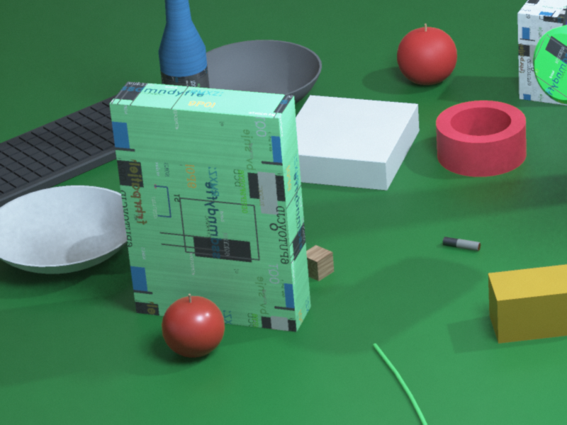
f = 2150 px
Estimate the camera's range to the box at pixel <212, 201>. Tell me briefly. Somewhere near 234 cm.
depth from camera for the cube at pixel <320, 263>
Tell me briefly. Approximately 247 cm.
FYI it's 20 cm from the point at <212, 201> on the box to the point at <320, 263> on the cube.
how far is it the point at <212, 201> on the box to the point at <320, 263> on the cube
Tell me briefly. 20 cm
